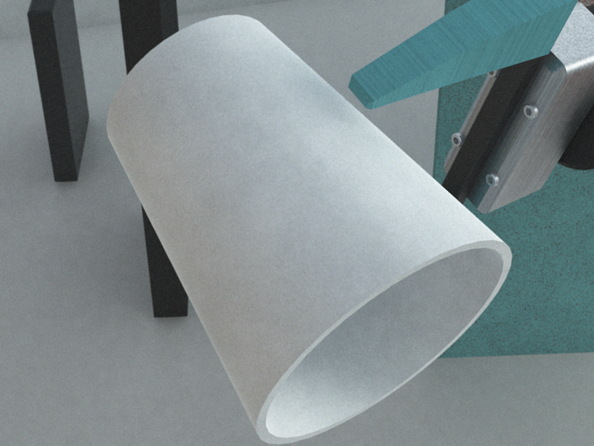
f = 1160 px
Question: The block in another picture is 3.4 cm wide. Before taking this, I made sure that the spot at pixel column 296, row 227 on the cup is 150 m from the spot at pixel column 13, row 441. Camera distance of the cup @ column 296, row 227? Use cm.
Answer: about 29.5 cm

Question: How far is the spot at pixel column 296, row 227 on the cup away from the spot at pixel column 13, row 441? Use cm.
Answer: It looks closer to 154.8 cm, so I'd double-check that 150 m.

